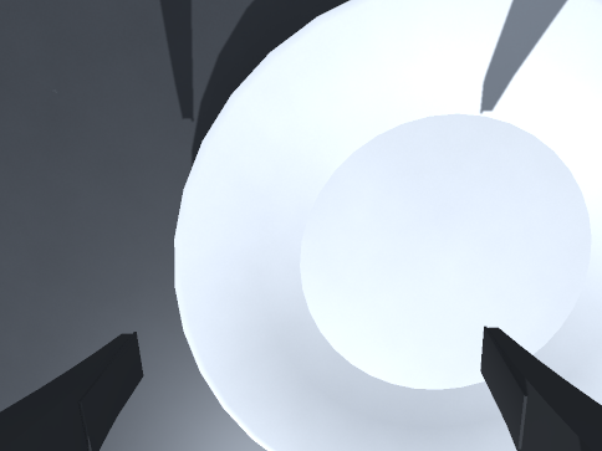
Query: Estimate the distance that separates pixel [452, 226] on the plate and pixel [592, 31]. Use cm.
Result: approximately 8.7 centimetres
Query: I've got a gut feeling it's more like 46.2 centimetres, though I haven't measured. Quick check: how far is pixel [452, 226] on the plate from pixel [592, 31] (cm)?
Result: approximately 8.7 centimetres
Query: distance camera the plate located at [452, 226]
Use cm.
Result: approximately 20.3 centimetres
